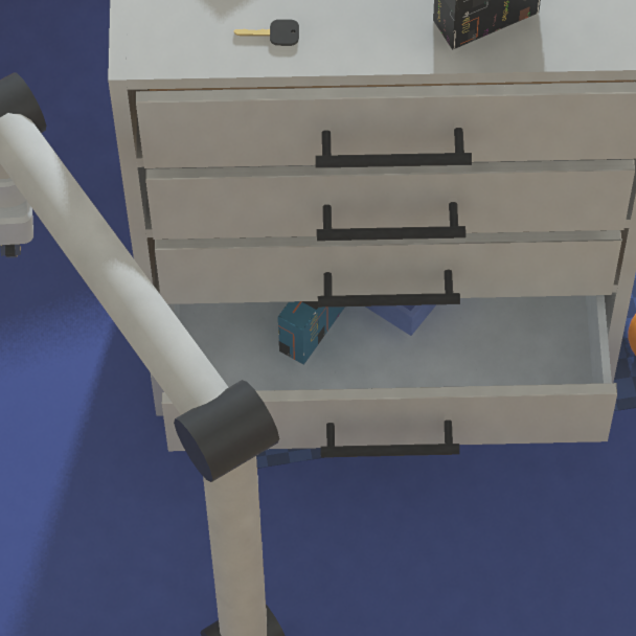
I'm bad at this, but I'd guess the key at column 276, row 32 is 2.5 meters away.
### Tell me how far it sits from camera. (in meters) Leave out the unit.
2.2

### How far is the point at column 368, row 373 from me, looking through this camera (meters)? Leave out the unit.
2.6

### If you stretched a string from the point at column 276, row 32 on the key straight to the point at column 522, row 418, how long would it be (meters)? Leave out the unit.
0.5

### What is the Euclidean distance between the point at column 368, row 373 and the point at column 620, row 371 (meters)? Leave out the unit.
0.3

